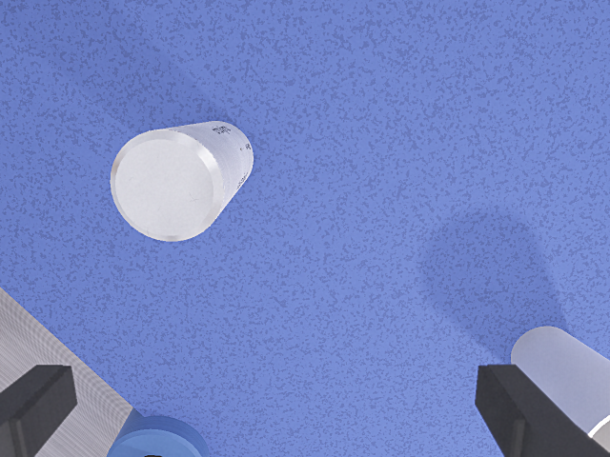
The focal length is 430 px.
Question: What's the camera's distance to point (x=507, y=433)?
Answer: 0.087m

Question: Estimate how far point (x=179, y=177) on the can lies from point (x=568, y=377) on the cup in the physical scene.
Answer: 0.291m

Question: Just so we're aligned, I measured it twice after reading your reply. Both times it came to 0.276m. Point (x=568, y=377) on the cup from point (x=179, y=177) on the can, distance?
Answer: 0.276m

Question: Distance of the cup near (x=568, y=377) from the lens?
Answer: 0.285m

